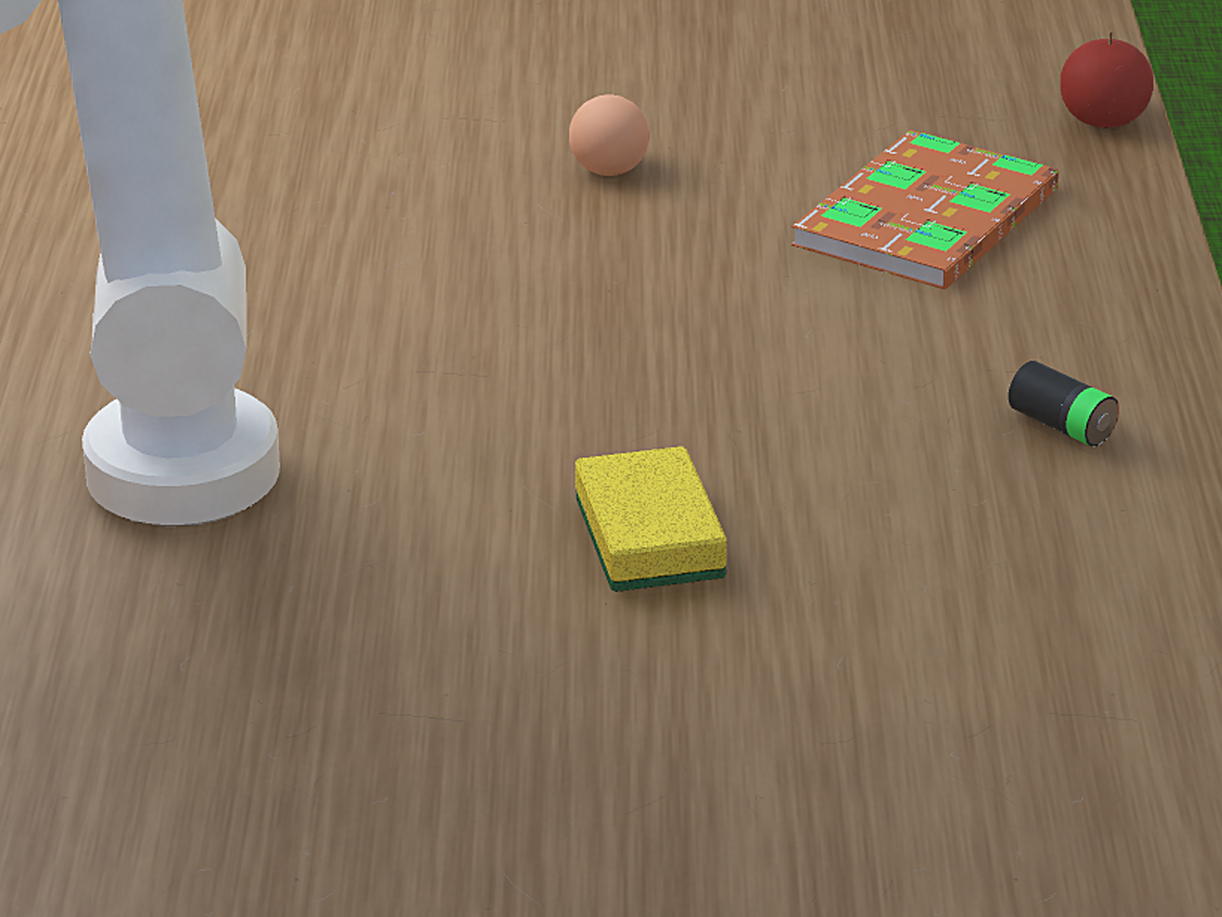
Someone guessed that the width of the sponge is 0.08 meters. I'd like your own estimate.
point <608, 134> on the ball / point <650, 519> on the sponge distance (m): 0.47
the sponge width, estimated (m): 0.07
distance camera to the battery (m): 2.02
